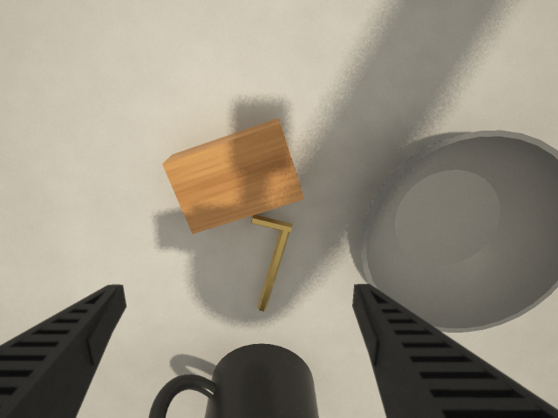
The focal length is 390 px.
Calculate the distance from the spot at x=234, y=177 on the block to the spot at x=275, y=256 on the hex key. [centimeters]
6.7 centimeters.

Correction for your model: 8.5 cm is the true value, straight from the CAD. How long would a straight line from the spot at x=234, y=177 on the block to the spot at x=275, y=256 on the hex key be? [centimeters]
8.5 centimeters.

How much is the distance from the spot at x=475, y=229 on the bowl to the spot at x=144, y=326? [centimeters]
29.9 centimeters.

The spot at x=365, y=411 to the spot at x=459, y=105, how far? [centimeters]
29.8 centimeters.

